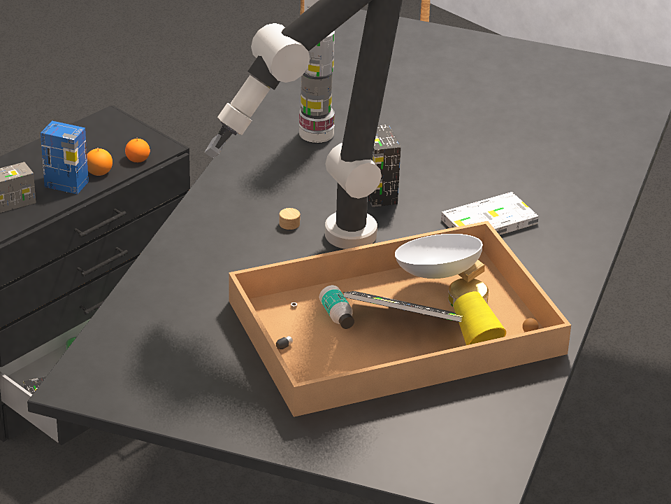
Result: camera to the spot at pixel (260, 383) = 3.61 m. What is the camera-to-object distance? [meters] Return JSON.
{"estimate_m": 3.61}
